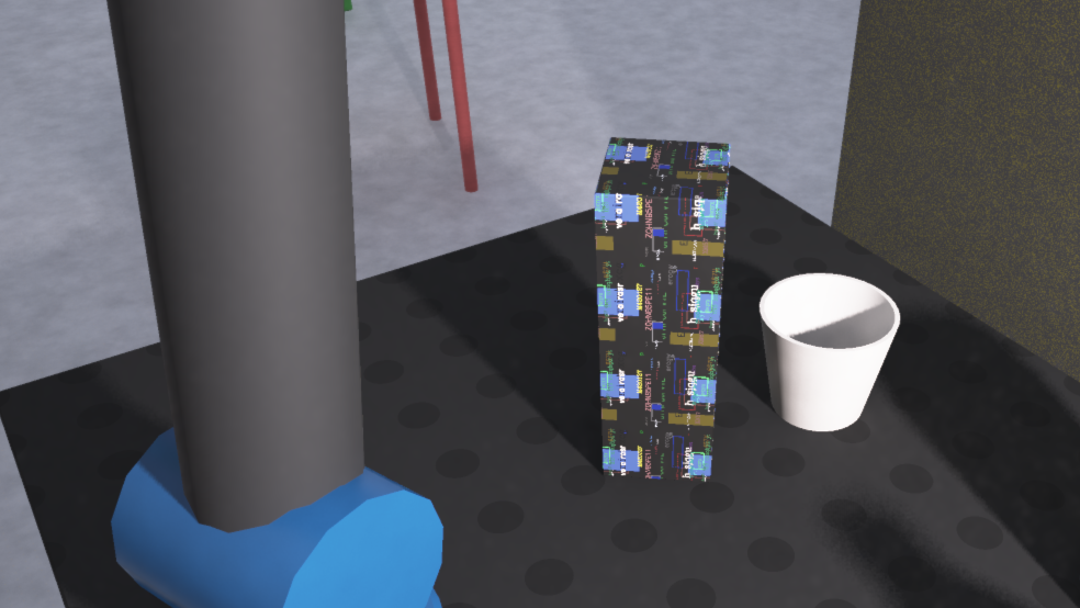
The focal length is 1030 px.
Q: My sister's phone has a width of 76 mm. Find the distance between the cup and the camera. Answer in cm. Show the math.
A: Physical size ≈ 8.0 cm
Edges: (762, 324), (877, 373)
Size in the image = √((877 - 762)² + (373 - 324)²) = 125 px
Distance from the camera = focal length · physical size / size in the image = 1030 · 8.0 / 125 = 65.9 cm
